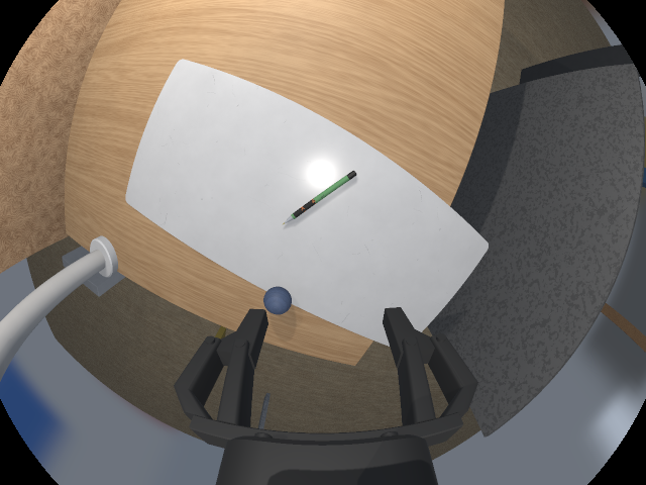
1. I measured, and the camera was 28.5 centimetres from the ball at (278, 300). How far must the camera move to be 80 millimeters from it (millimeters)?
205
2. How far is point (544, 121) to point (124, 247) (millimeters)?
1029
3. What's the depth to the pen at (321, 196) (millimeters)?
269
